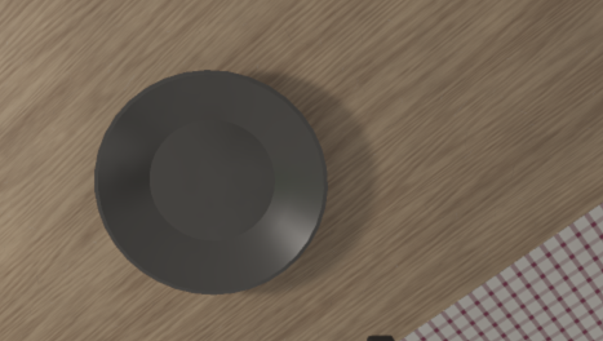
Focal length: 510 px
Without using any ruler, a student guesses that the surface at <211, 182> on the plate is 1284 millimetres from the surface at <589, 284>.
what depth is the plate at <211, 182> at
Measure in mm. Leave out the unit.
385

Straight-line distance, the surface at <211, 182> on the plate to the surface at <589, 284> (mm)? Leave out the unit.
1204

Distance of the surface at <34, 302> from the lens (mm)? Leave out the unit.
397

